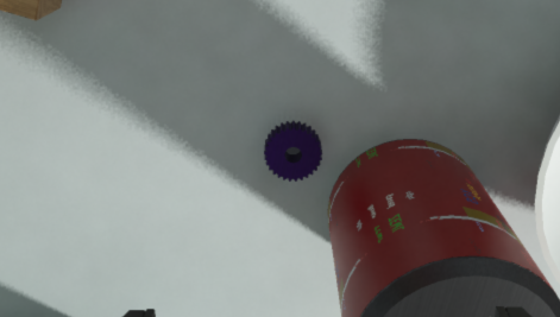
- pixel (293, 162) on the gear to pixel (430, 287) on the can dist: 0.109 meters
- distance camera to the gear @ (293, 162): 0.288 meters
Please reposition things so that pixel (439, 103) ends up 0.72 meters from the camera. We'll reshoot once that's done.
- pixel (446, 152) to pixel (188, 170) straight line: 0.119 meters
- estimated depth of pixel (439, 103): 0.286 meters
